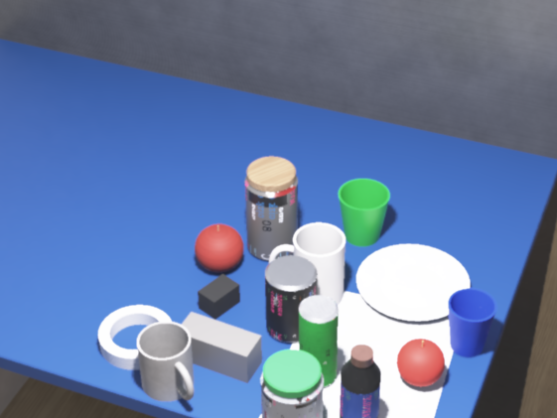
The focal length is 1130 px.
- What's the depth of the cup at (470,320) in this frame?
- Around 1.55m.
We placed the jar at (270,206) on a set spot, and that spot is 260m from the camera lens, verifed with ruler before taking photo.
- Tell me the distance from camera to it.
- That 260m doesn't fit this picture. I'd estimate 1.69m.
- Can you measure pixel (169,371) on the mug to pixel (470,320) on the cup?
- Around 0.42m.
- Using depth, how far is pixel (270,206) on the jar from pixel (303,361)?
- Around 0.31m.
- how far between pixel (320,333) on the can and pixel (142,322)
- Around 0.31m.
